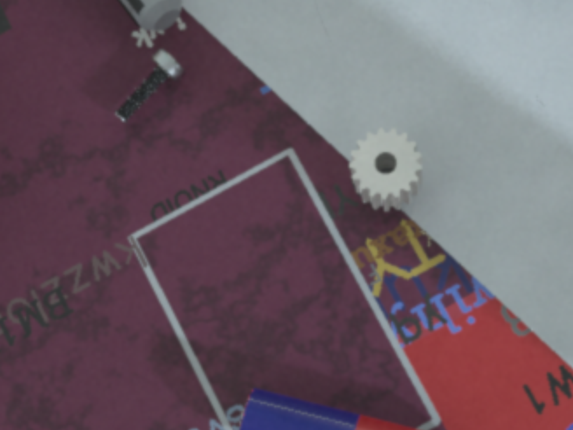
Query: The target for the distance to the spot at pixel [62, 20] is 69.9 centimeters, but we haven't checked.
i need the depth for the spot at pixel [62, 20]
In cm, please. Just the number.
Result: 34.4
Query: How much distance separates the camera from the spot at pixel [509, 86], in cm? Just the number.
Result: 32
